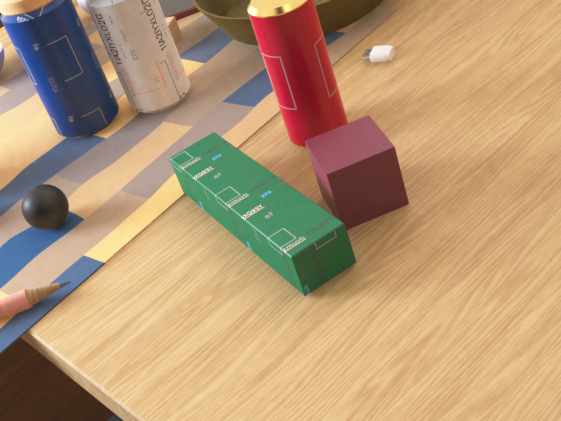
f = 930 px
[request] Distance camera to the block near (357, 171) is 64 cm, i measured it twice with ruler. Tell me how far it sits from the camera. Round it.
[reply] 64 cm.
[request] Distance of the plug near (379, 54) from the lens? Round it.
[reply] It's 83 cm away.
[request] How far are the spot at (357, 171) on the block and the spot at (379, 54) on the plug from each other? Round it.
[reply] Straight line: 23 cm.
